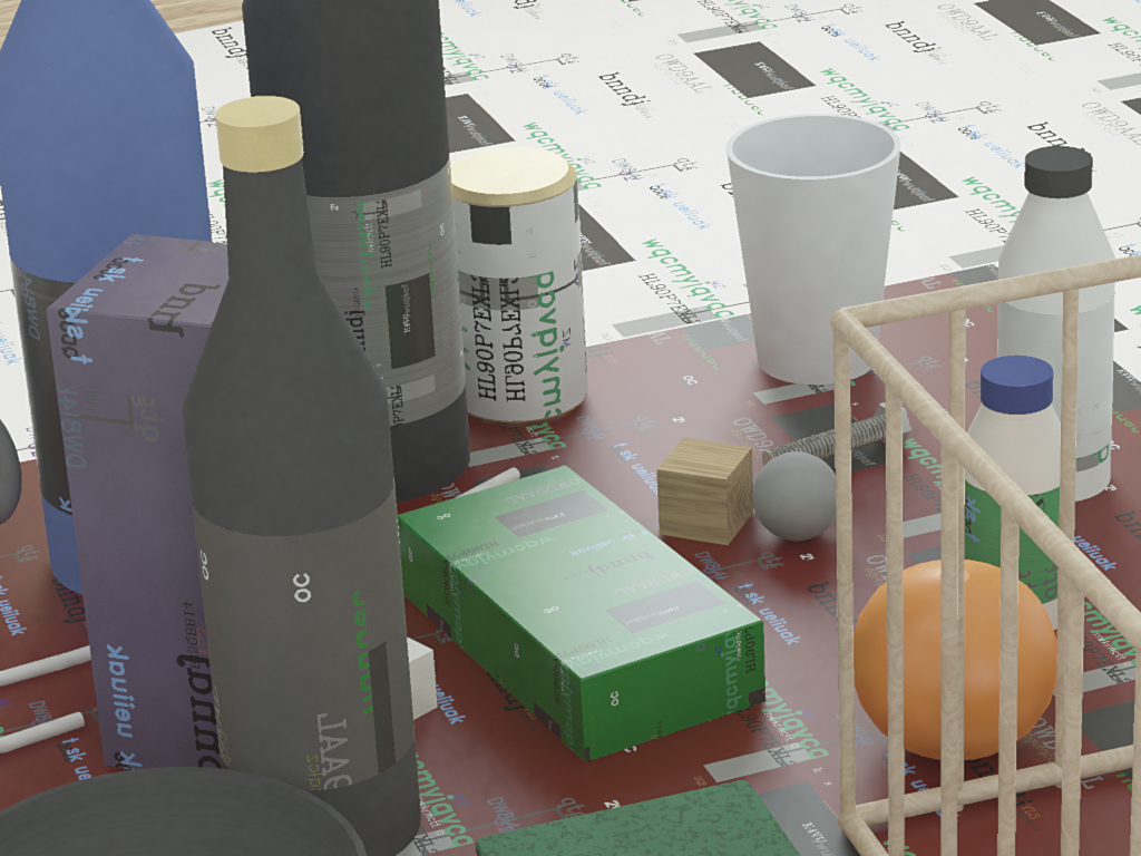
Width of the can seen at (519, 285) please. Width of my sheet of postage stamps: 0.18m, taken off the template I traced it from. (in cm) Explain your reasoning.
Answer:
Distance from the camera ≈ 163.3 cm
Opposite edges: (459, 290), (582, 282)
Span in the image = √((582 − 459)² + (290 − 282)²) = 123 px
Focal length ≈ 3420 px
Actual span = distance from the camera × span in the image / focal length = 163.3 × 123 / 3420 = 5.9 cm
